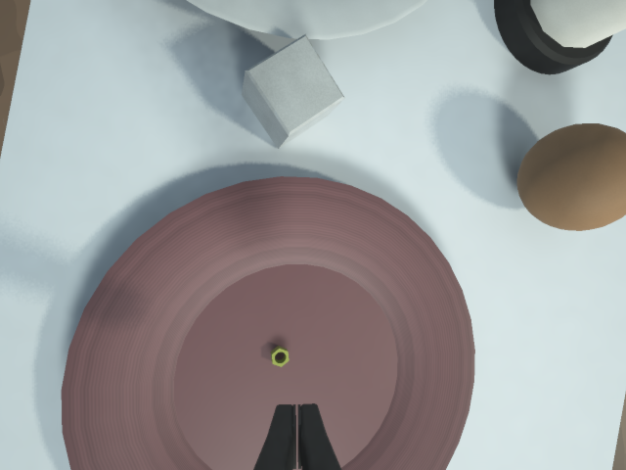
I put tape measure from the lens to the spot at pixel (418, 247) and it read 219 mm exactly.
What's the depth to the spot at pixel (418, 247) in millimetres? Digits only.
219

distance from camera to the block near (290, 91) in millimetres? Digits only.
174

